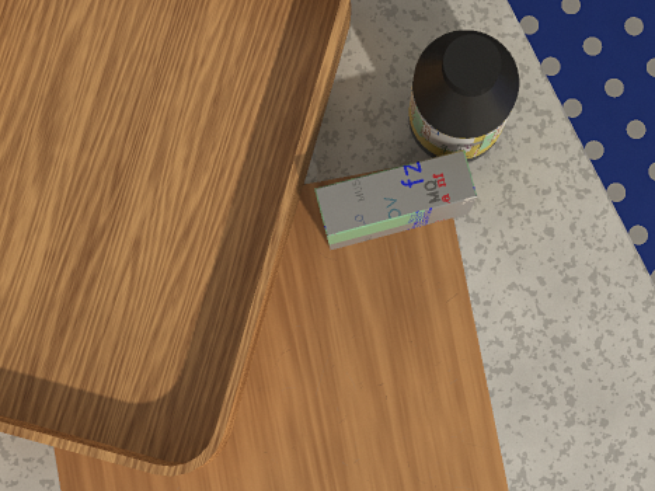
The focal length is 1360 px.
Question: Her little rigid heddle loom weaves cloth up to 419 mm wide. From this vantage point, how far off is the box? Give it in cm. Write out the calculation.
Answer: Physical span ≈ 8.5 cm
Edge pixels: (323, 219), (471, 179)
Span in pixels = sqrt((471 - 323)^2 + (219 - 179)^2) = 153 px
Depth = focal length * physical span / span in pixels = 1360 * 8.5 / 153 = 75.6 cm
